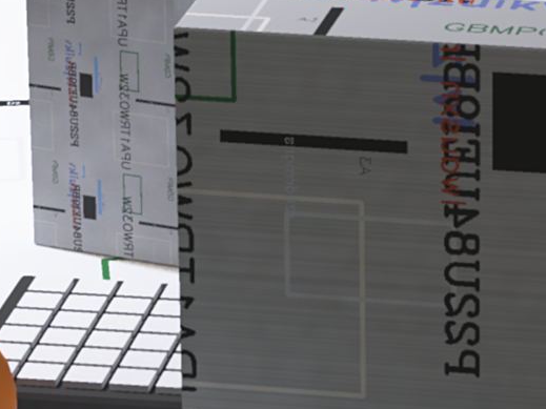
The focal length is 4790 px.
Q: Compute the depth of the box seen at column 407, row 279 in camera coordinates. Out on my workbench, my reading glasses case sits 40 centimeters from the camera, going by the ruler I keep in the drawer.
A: Around 174 centimeters
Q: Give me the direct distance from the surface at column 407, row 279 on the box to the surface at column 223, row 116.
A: Around 9 centimeters
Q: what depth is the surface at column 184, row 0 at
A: Around 205 centimeters
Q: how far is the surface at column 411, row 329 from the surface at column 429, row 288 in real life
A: Around 2 centimeters
